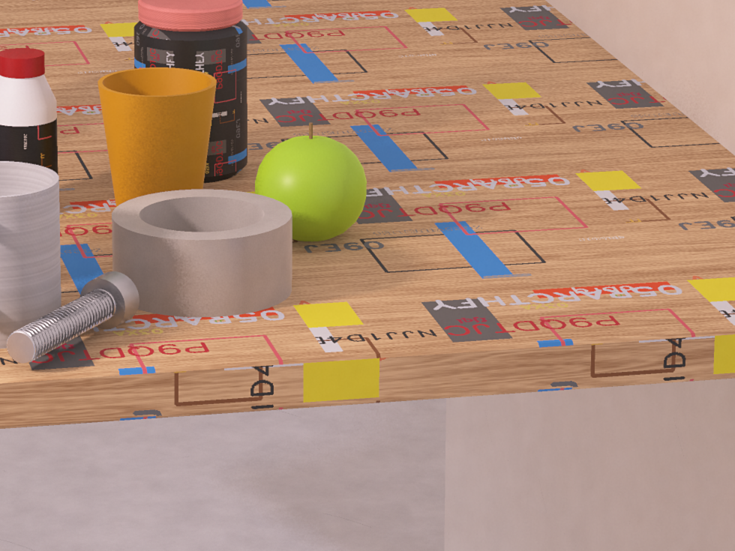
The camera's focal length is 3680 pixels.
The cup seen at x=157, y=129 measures 7 cm across.
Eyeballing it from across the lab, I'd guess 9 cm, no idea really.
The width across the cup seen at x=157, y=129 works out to 7 cm.
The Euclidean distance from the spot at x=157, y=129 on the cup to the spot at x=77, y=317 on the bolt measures 25 cm.
